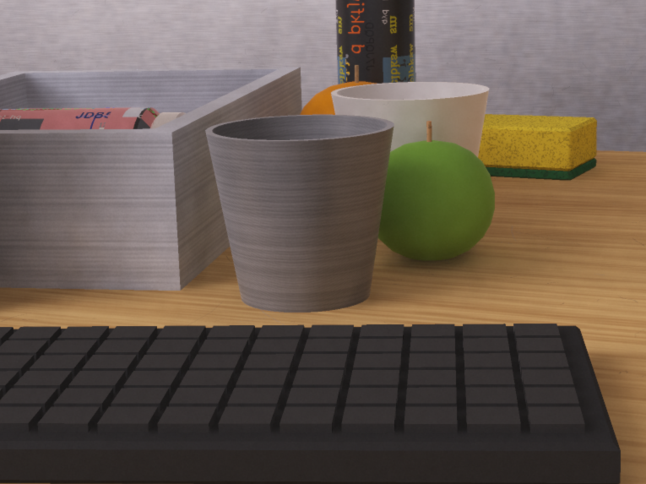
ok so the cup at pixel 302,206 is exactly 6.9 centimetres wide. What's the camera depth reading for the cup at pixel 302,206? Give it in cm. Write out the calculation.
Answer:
Actual span ≈ 6.9 cm (given)
Opposite edges: (223, 213), (381, 213)
Span in pixels = 381 - 223 = 158 px
Focal length ≈ 1440 px
Depth = focal length · actual span / span in pixels = 1440 · 6.9 / 158 = 62.9 cm
